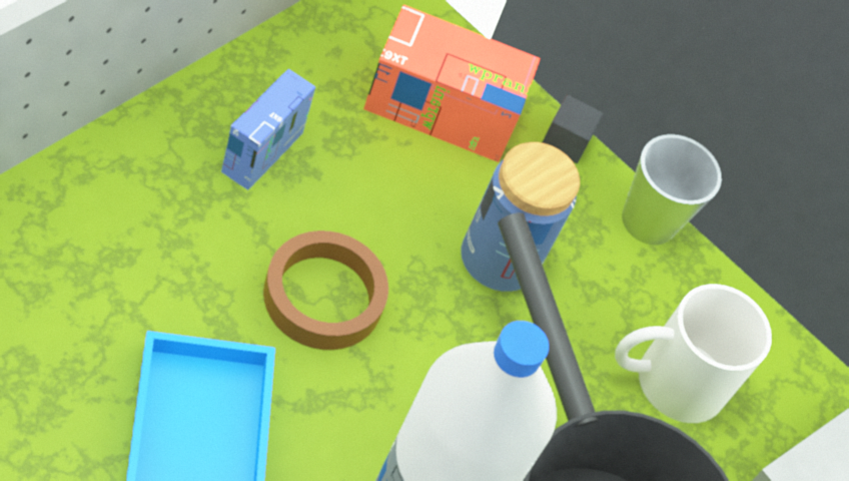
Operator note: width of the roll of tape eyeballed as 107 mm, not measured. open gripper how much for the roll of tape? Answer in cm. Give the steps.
Distance from the camera ~ 126.4 cm
Opposite edges: (267, 270), (383, 309)
Span in the image = sqrt((383 - 267)**2 + (309 - 270)**2) = 122 px
Focal length ~ 1570 px
True span = distance from the camera * span in the image / focal length = 126.4 * 122 / 1570 = 9.8 cm
